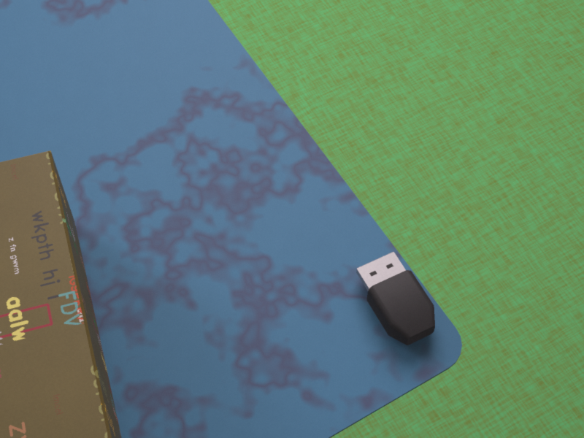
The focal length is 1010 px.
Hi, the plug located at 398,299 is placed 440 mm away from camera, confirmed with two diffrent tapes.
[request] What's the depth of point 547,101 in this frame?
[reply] 1829 mm
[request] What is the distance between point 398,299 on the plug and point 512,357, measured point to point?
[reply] 1173 mm
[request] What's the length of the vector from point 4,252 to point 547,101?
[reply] 1560 mm
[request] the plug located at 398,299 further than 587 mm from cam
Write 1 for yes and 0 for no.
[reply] 0
